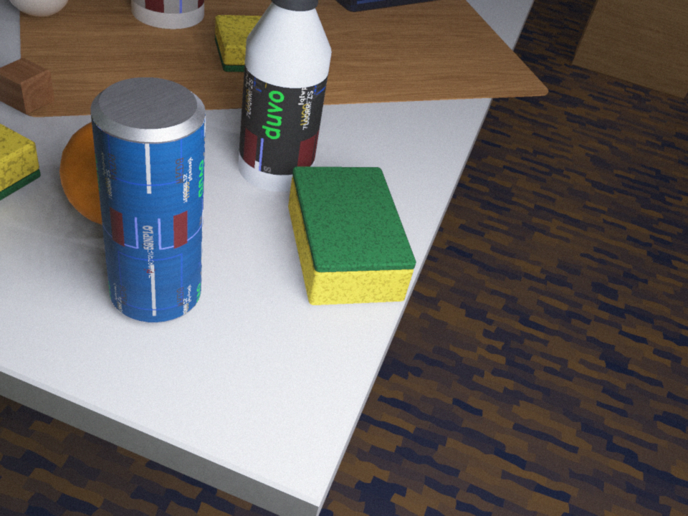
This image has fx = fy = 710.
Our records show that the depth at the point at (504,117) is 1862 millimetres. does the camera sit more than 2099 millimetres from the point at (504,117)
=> No.
